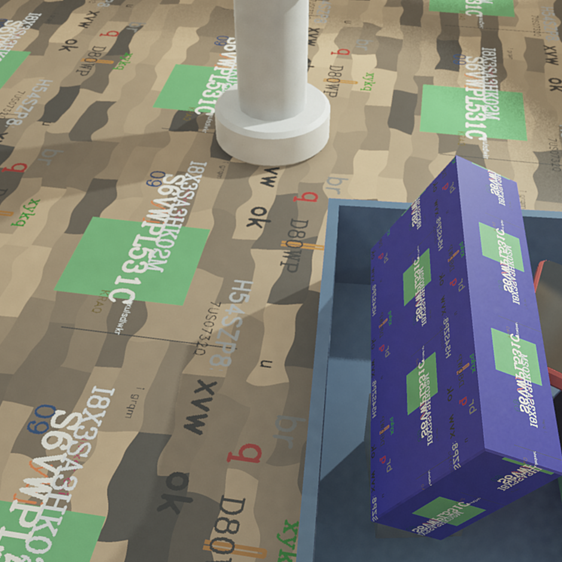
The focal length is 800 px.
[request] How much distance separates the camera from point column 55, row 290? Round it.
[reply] Estimated at 58 centimeters.
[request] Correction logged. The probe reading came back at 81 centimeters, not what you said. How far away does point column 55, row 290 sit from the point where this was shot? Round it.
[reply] 81 centimeters.
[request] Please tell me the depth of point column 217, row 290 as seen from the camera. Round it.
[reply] That's 81 centimeters.
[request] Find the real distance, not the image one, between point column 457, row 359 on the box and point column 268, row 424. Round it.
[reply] Straight line: 24 centimeters.
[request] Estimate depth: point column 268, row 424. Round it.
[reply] Depth: 69 centimeters.
